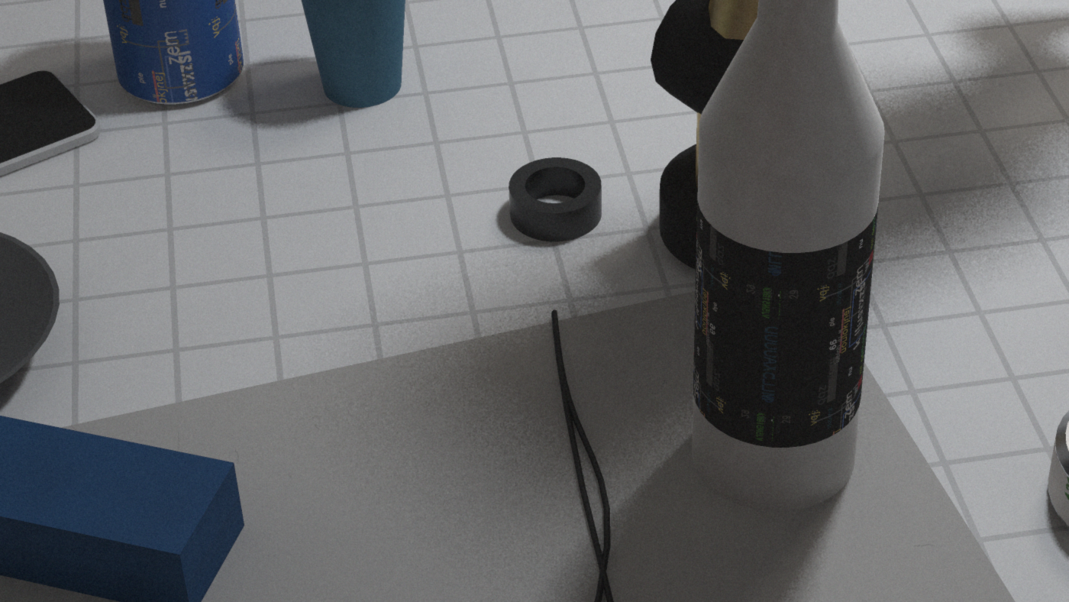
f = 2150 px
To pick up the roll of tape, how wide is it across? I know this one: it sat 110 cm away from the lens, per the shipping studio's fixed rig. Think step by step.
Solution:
Distance from the camera = 110.0 cm, as given
Endpoints: (509, 199), (601, 199)
Size in the image = 601 - 509 = 92 px
Physical size = distance from the camera * size in the image / focal length = 110.0 * 92 / 2150 = 4.7 cm
